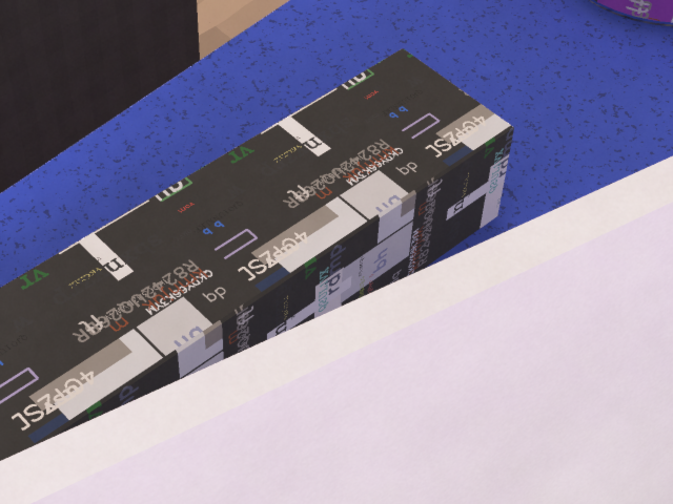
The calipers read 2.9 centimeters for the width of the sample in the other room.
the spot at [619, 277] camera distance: 18.5 centimeters
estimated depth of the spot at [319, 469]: 17.6 centimeters
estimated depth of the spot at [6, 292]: 33.1 centimeters
